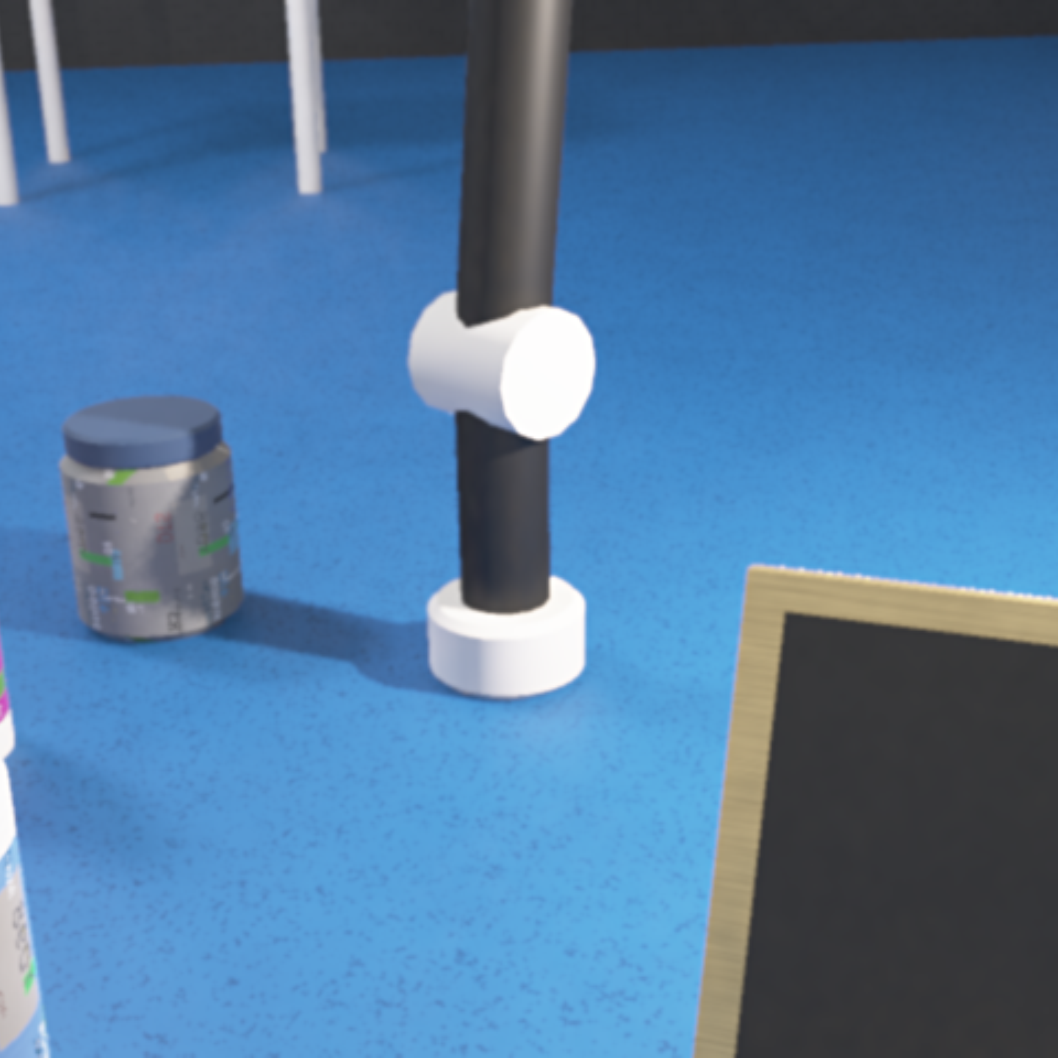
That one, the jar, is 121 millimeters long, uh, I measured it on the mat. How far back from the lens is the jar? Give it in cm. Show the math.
True size ≈ 12.1 cm, as given
Endpoints: (137, 398), (167, 639)
Size in pixels = √((167 − 137)² + (639 − 398)²) = 243 px
Focal length ≈ 1570 px
Distance from the camera = focal length × true size ÷ size in pixels = 1570 × 12.1 ÷ 243 = 78.2 cm
